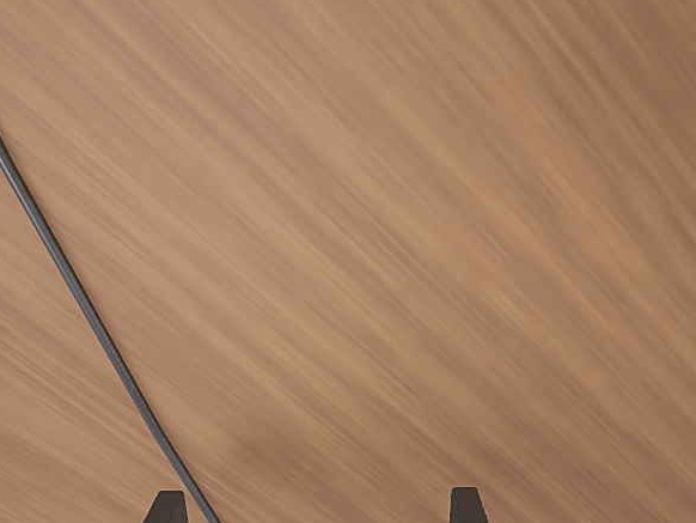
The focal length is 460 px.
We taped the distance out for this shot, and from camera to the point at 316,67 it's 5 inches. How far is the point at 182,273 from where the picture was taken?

The camera is 5.9 inches from the point at 182,273.

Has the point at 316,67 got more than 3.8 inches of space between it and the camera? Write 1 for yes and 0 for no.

1

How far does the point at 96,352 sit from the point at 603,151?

It comes to 7 inches.

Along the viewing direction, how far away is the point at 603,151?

The camera is 5.3 inches from the point at 603,151.

